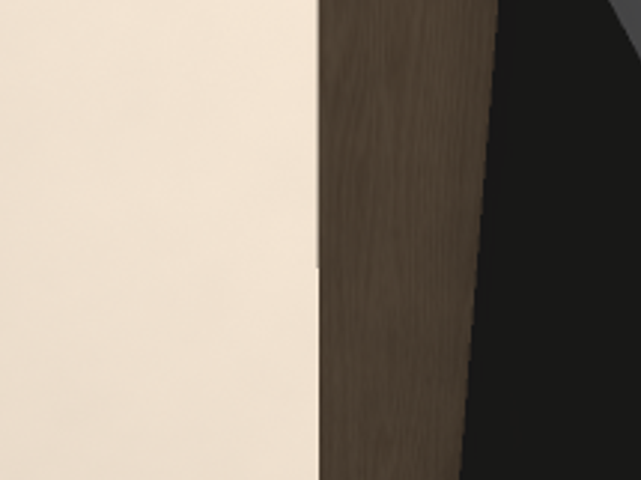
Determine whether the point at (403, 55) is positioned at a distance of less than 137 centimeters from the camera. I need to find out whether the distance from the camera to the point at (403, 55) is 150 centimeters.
yes
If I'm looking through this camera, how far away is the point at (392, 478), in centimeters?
139 centimeters
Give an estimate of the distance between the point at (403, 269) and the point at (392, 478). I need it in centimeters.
24 centimeters
